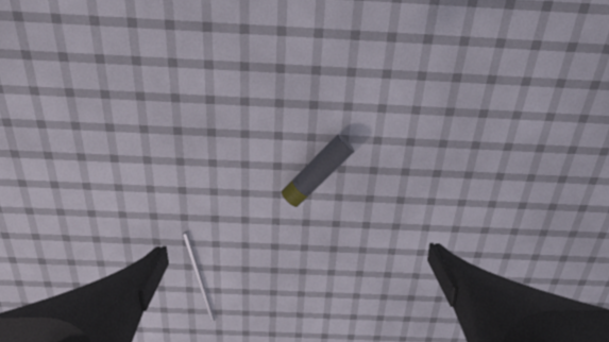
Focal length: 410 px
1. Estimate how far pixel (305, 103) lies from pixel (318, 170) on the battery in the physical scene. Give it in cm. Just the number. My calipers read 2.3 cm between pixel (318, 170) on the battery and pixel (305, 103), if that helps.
2.3
